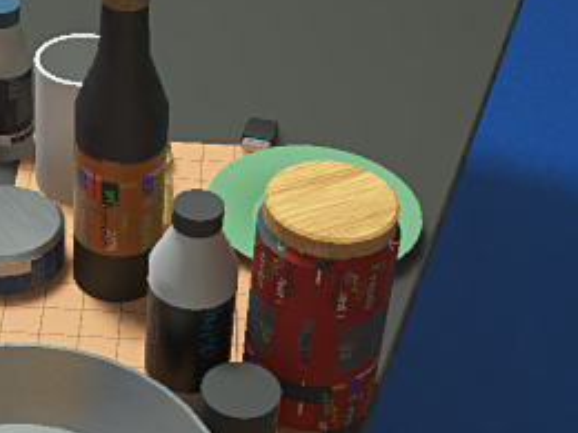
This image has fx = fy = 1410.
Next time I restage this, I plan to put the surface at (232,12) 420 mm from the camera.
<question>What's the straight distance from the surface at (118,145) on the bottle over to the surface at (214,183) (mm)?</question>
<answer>180 mm</answer>
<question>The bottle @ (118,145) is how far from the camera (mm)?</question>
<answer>861 mm</answer>
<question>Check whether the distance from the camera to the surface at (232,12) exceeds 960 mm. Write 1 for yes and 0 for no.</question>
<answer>1</answer>
